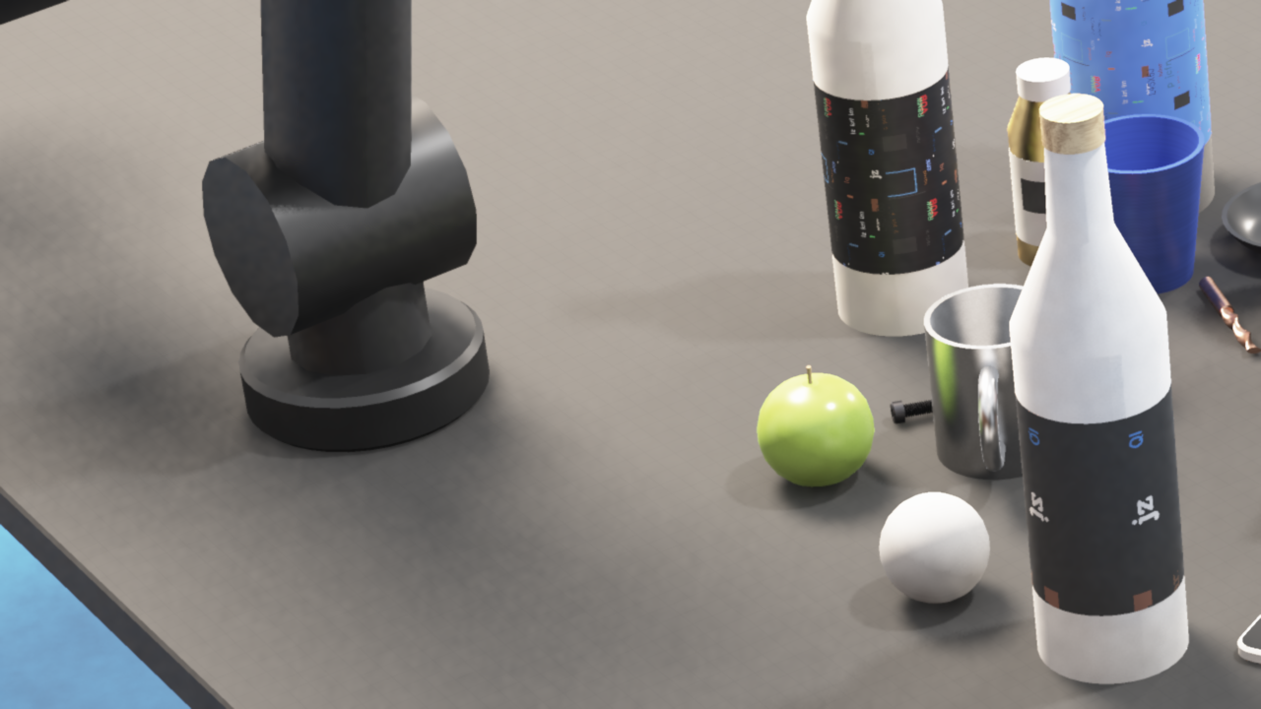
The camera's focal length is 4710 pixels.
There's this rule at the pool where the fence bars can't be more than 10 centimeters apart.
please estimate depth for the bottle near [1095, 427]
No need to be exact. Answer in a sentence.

The distance from the camera to the bottle near [1095, 427] is 227 centimeters.

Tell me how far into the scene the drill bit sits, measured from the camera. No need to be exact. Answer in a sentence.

The camera depth at the drill bit is 265 centimeters.

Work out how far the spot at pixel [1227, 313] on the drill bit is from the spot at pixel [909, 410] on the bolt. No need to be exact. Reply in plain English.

Straight-line distance, the spot at pixel [1227, 313] on the drill bit to the spot at pixel [909, 410] on the bolt: 20 centimeters.

